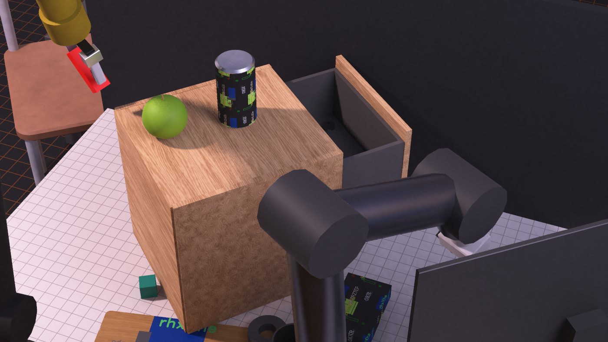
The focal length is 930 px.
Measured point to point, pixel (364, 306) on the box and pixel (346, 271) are 4.7 inches apart.
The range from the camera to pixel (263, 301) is 66.1 inches.
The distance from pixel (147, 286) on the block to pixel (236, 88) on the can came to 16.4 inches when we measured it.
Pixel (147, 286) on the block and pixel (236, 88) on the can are 16.4 inches apart.
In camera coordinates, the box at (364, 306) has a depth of 64.9 inches.
